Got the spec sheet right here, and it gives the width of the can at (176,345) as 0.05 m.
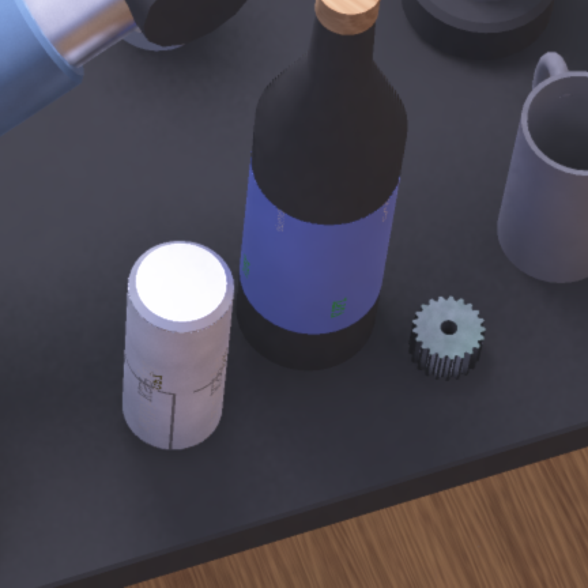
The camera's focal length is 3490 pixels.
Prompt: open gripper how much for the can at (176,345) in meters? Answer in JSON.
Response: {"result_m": 0.05}

